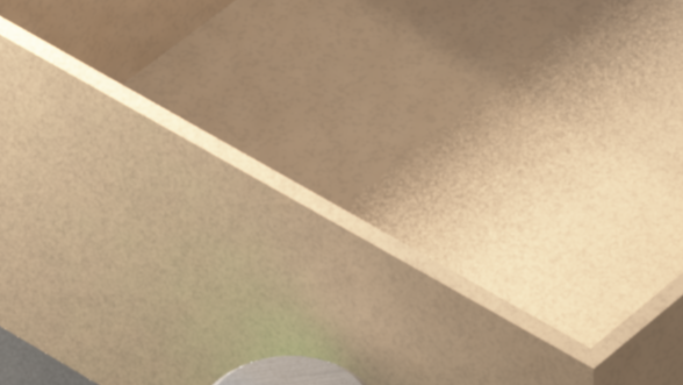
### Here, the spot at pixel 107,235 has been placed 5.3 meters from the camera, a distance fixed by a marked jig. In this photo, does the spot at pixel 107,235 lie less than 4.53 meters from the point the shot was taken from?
No.

